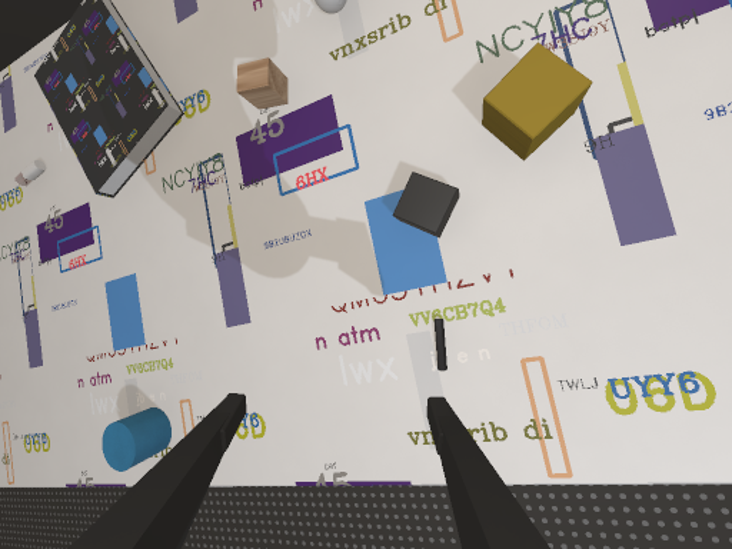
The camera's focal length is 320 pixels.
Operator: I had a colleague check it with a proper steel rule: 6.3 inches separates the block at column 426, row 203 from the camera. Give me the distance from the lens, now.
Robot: 6.3 inches
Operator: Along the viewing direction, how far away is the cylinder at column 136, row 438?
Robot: roughly 8.4 inches
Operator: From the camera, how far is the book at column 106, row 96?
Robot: roughly 9.7 inches
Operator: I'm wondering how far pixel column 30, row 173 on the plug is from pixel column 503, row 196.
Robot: roughly 15.7 inches
